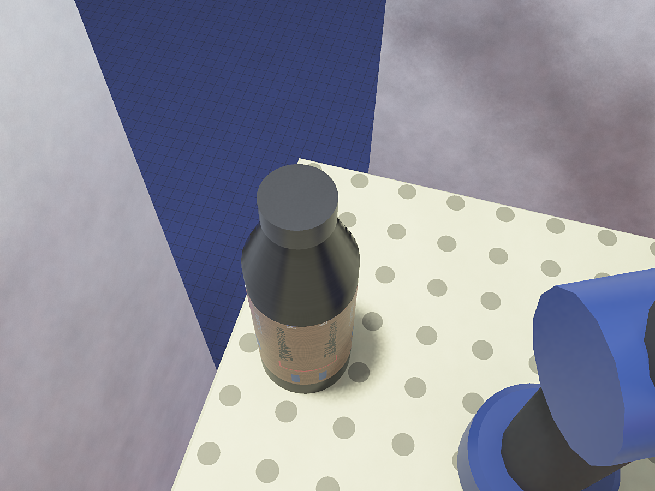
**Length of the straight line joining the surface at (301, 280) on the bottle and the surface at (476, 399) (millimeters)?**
150 mm

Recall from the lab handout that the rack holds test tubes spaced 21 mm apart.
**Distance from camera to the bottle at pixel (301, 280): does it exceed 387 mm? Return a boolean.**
false

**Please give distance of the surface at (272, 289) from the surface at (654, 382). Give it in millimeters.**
142 mm

